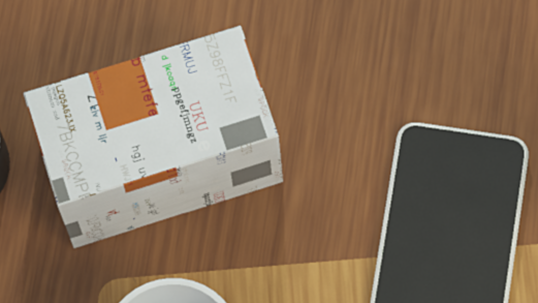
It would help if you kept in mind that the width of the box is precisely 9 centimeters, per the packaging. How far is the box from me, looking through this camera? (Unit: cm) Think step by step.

True size ≈ 9.0 cm (your figure)
Edges: (48, 170), (265, 101)
Apparent size = sqrt((265 - 48)^2 + (170 - 101)^2) = 228 px
Focal length ≈ 2480 px
Distance = focal length * true size / apparent size = 2480 * 9.0 / 228 = 97.9 cm
